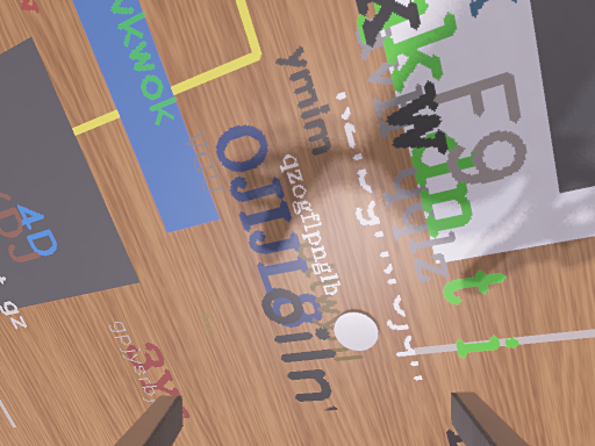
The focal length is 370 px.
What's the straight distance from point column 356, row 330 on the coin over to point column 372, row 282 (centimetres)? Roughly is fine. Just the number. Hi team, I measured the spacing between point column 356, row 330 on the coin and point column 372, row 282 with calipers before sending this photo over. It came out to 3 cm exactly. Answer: 3
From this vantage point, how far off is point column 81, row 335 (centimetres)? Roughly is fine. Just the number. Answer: 27
